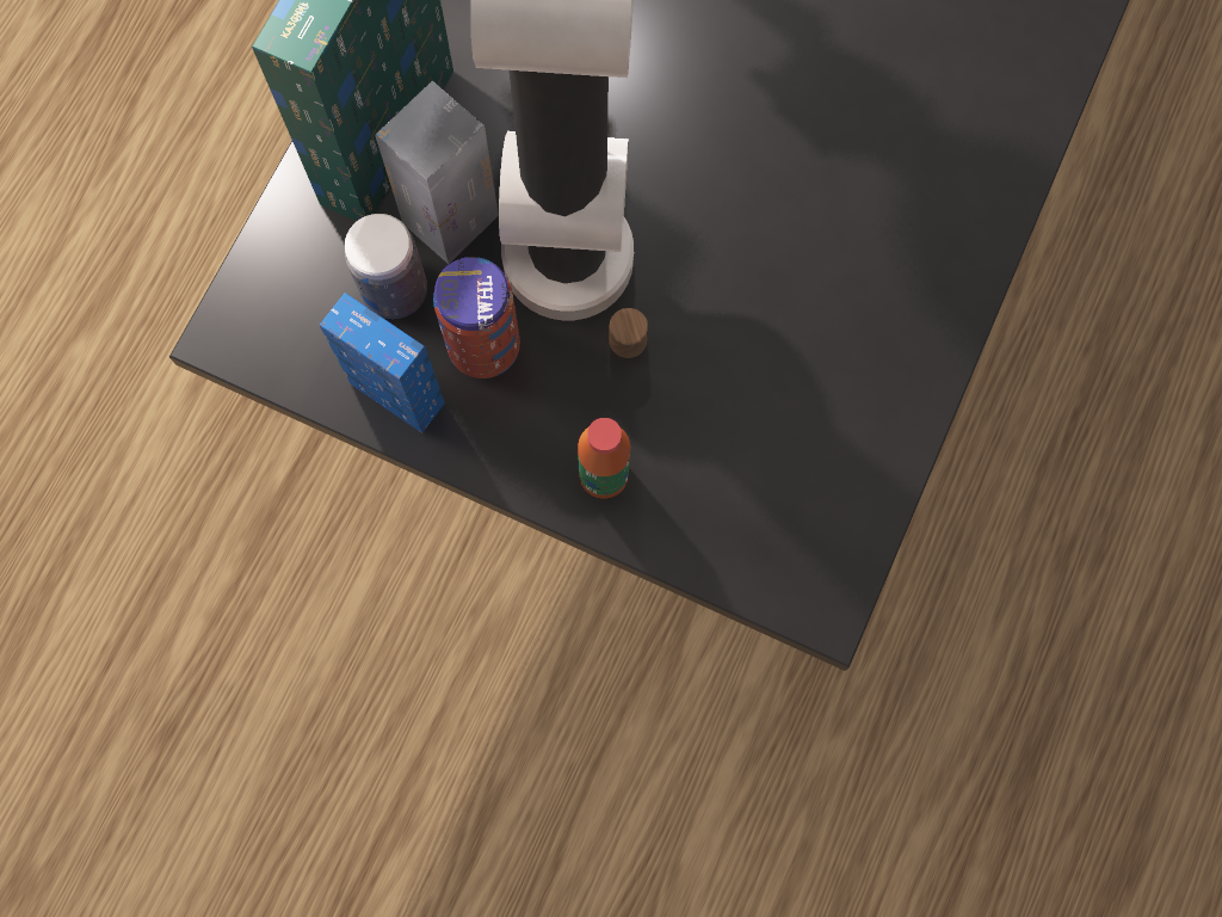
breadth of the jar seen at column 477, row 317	0.07 m
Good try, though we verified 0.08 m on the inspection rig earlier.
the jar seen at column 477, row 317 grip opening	0.08 m
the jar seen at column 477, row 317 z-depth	1.54 m
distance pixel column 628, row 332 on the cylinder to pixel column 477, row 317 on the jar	0.2 m
